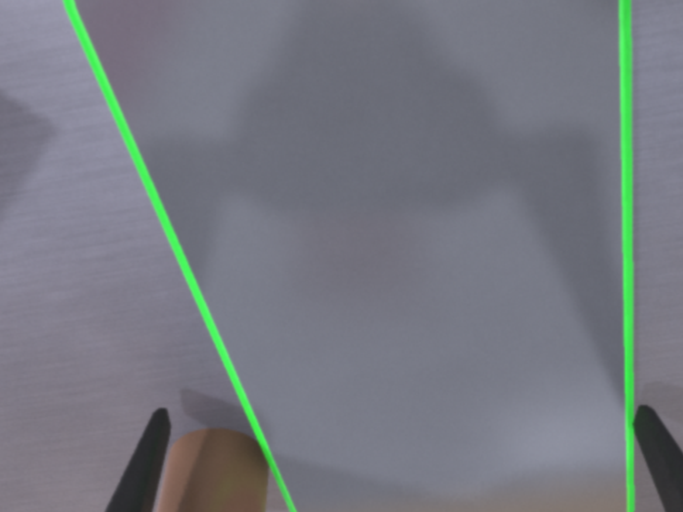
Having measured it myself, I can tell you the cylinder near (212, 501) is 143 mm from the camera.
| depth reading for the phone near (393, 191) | 113 mm |
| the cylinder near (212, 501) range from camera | 143 mm |
